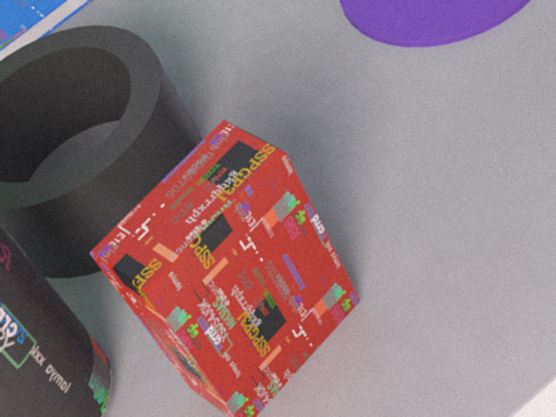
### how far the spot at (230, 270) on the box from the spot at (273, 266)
Roughly 2 cm.

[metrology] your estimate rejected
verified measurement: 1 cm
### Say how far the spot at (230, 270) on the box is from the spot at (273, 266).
It's 1 cm, as stated.

